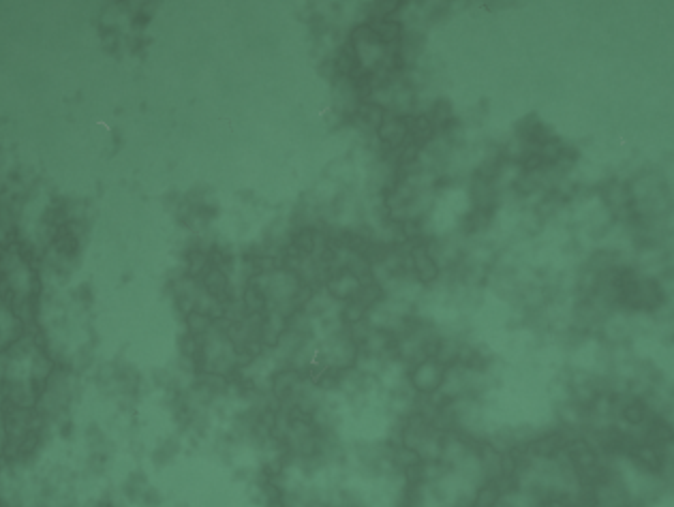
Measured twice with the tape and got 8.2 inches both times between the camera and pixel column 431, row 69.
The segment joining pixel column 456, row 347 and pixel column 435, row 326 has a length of 0.3 inches.
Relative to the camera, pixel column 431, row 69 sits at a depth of 8.2 inches.
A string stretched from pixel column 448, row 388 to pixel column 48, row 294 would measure 4.6 inches.
